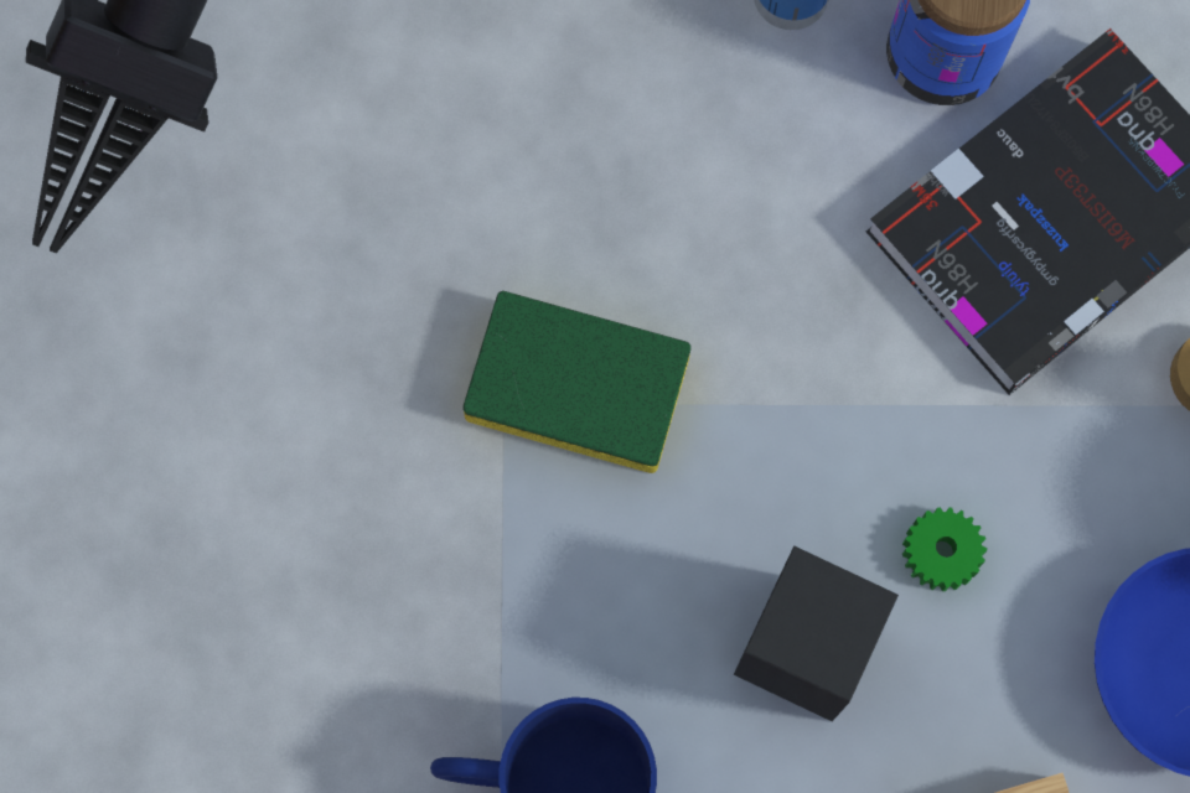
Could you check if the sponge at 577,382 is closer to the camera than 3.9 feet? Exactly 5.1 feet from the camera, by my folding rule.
Nope.
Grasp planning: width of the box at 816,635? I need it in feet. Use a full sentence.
The width across the box at 816,635 works out to 0.2 feet.
